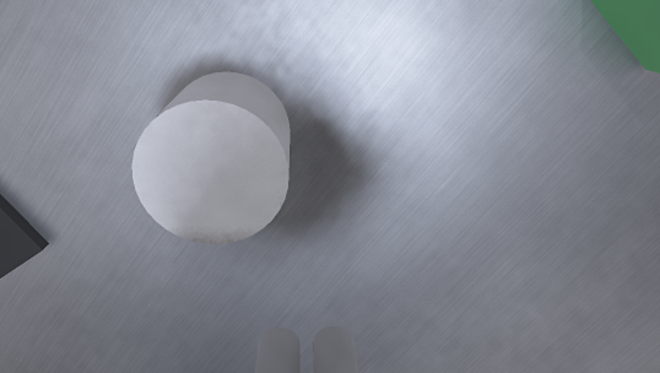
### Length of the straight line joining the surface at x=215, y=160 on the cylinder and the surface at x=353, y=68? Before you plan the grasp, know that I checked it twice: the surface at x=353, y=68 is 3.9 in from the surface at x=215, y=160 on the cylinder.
3.9 in

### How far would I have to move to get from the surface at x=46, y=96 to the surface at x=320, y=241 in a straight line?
Approximately 7.1 in

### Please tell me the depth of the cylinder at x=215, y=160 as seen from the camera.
Approximately 8.5 in

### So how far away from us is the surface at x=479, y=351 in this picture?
Approximately 14 in

